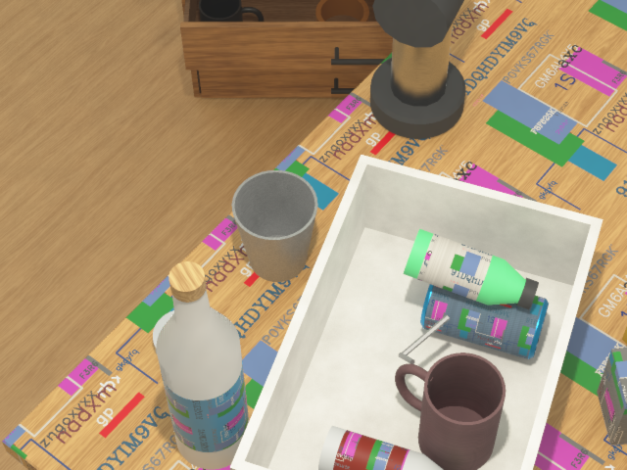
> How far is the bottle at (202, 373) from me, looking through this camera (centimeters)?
119 centimetres
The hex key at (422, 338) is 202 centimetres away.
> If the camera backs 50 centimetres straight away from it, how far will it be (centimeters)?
252 centimetres
